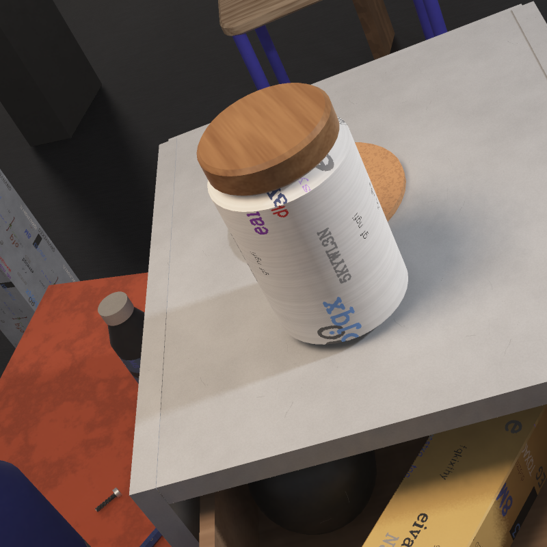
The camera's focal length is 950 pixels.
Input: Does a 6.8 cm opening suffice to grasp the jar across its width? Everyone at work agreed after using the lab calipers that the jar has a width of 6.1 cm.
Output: yep
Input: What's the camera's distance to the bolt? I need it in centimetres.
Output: around 78.3 cm
